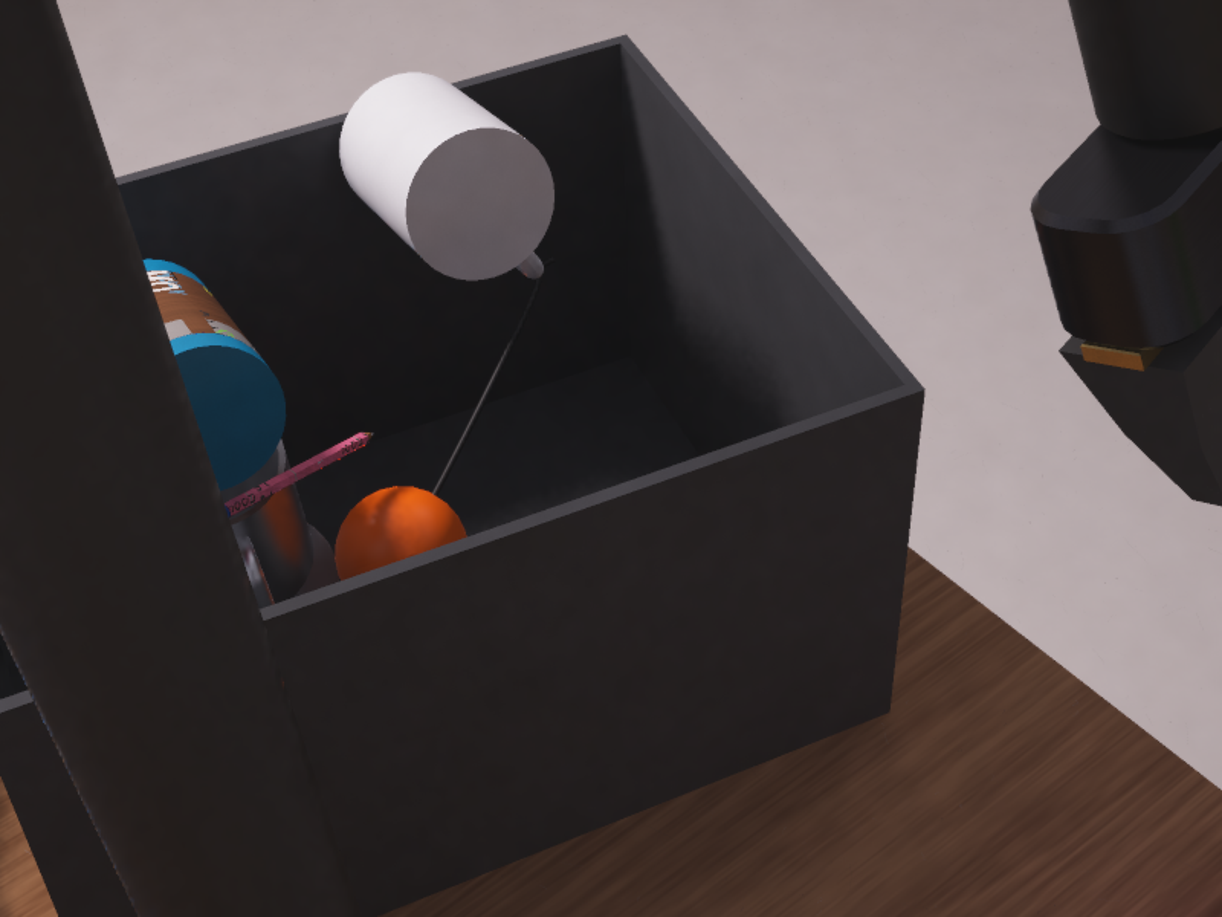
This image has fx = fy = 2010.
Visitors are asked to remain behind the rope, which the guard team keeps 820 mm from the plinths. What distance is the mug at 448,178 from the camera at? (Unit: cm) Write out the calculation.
True size ≈ 7.1 cm
Edge pixels: (406, 244), (499, 120)
Apparent size = √((499 - 406)² + (244 - 120)²) = 155 px
Depth = focal length · true size / apparent size = 2010 · 7.1 / 155 = 92.1 cm
